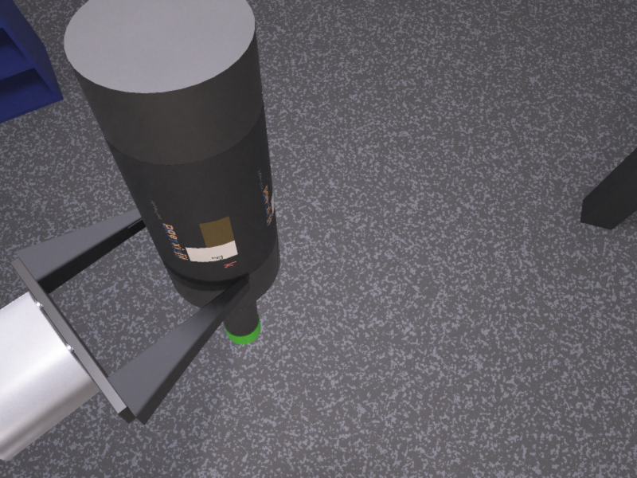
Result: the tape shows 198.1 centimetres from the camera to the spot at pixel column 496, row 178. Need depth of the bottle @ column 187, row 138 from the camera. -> 30.4 centimetres
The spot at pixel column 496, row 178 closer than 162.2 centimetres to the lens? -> no
